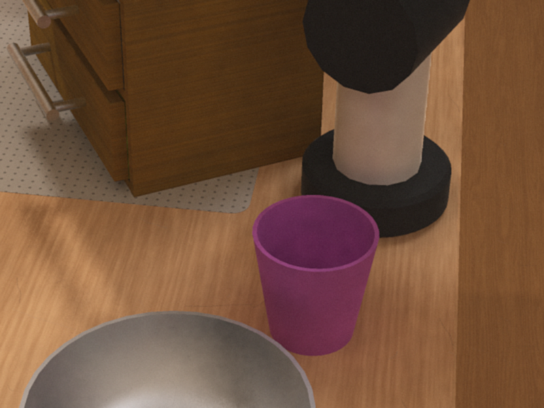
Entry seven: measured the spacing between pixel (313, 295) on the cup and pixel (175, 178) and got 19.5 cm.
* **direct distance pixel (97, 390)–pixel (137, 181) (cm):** 19.5
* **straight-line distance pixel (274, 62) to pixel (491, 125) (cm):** 111.2
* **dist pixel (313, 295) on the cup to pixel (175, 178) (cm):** 19.5
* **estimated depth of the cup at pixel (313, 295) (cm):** 71.6
